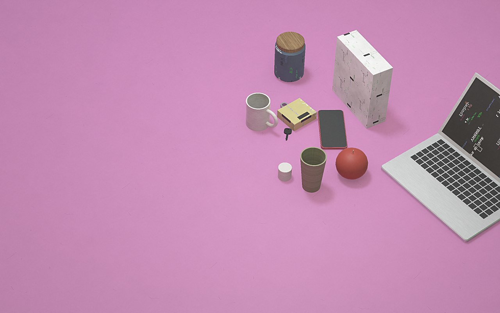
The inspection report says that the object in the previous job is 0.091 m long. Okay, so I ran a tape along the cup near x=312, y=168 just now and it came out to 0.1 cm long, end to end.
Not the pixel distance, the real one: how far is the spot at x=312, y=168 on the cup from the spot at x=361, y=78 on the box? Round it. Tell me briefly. approx 0.3 m
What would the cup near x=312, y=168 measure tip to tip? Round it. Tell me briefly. Roughly 0.1 m. The 0.1 cm figure must have the wrong number or unit.
